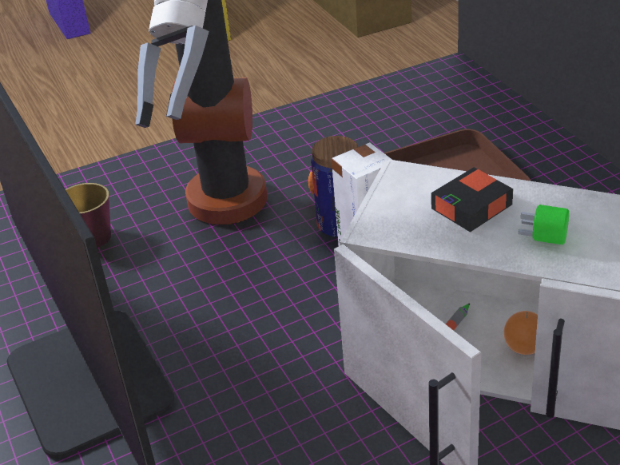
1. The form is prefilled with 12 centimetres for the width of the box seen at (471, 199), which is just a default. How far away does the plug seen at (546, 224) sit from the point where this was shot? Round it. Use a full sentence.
The distance between the lens and the plug seen at (546, 224) is 118 centimetres.
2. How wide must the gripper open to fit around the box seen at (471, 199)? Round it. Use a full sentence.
For the box seen at (471, 199), the width is 9 centimetres.
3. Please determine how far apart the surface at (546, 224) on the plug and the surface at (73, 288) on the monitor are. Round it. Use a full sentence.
In the real scene, the surface at (546, 224) on the plug and the surface at (73, 288) on the monitor are separated by 54 centimetres, point to point.
